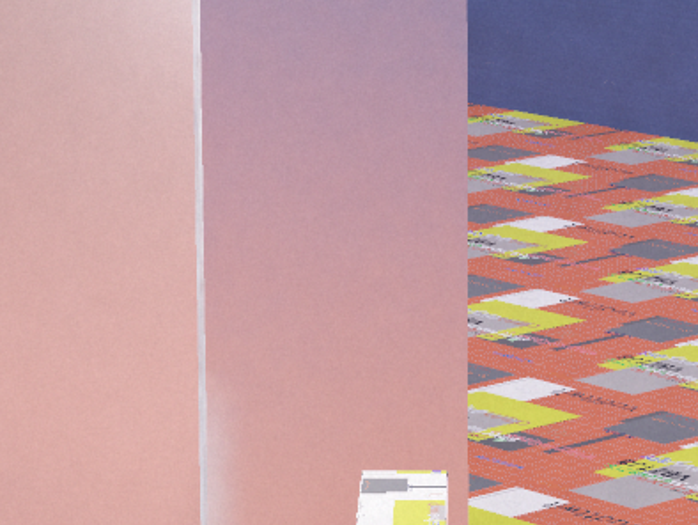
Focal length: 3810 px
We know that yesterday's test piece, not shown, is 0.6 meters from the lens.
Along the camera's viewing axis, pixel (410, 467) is 2.6 meters out.
